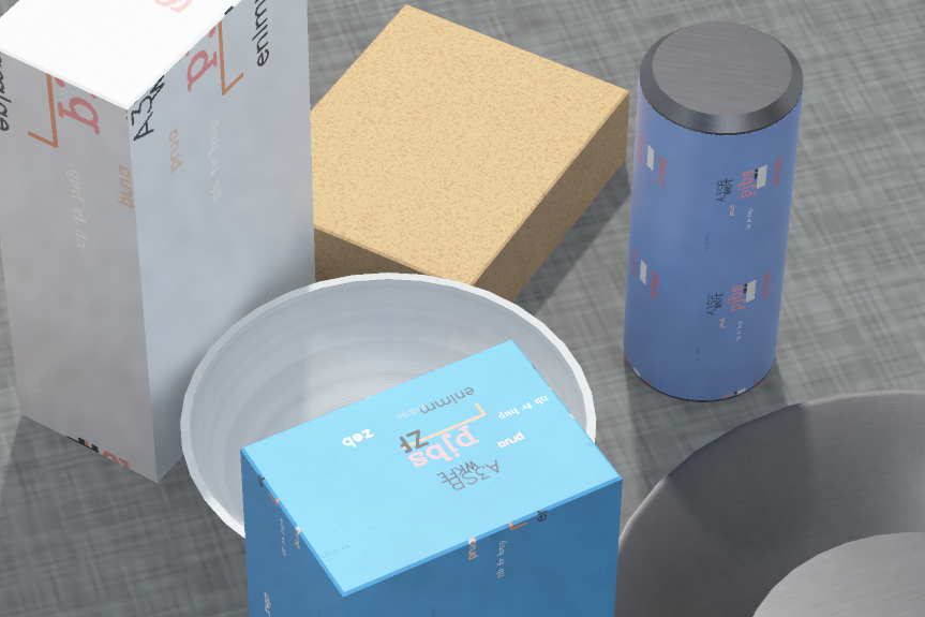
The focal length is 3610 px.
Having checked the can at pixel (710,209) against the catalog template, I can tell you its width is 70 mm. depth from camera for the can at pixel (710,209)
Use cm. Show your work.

True size = 7.0 cm, as given
Edge pixels: (632, 203), (788, 220)
Size in pixels = sqrt((788 - 632)**2 + (220 - 203)**2) = 157 px
Distance from the camera = focal length * true size / size in pixels = 3610 * 7.0 / 157 = 161.0 cm
